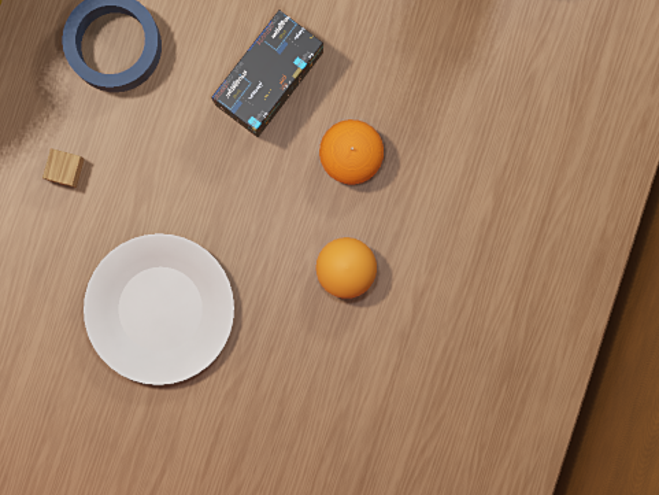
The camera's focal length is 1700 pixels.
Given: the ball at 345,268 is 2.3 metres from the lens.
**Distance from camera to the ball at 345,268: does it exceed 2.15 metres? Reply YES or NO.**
YES

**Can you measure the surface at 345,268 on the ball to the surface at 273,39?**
0.32 metres

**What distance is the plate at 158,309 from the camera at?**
2.38 metres

